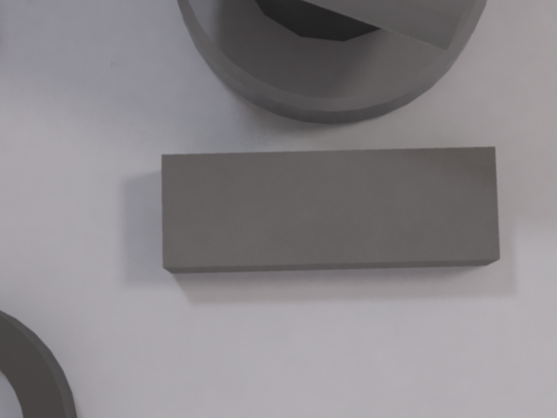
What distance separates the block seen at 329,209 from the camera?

47.8 cm

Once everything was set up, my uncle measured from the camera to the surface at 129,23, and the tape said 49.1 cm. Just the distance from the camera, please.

49.1 cm

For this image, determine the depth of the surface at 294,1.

41.5 cm

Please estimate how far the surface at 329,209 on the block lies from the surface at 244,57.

6.1 cm

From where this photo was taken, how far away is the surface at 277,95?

45.6 cm

